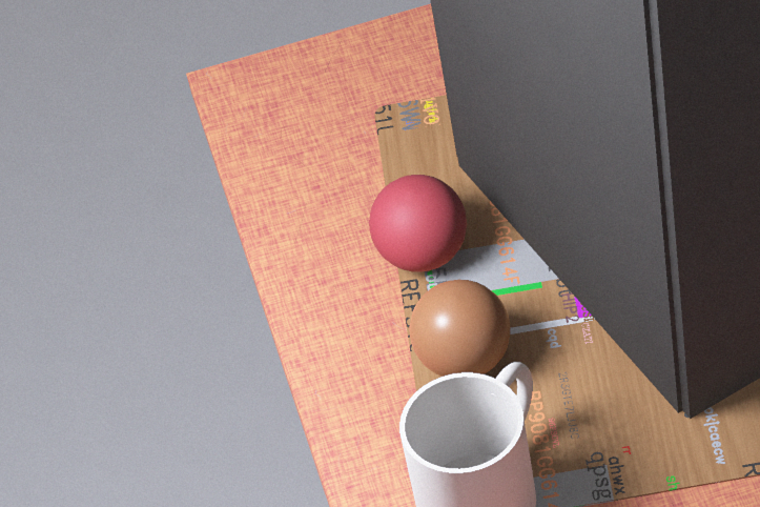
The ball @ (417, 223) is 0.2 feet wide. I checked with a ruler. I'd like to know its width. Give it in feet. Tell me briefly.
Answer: Based on your figure, 0.2 feet.
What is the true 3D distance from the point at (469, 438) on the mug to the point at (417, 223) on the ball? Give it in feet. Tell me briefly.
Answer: 0.5 feet
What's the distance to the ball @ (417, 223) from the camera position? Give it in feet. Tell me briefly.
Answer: Depth: 5.7 feet.
